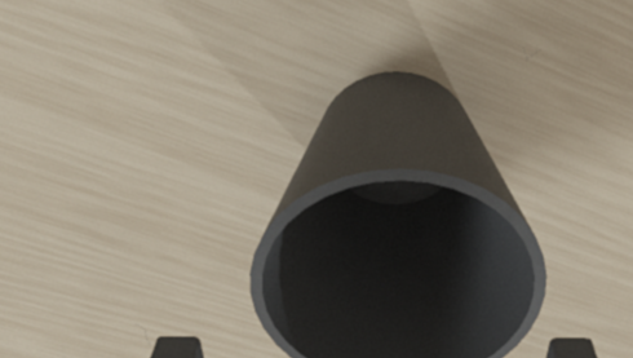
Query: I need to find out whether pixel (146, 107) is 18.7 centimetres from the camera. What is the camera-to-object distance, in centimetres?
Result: 23.5
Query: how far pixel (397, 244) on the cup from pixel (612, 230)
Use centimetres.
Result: 8.5
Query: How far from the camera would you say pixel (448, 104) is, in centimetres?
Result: 20.3
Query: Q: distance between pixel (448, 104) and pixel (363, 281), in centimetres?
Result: 6.1
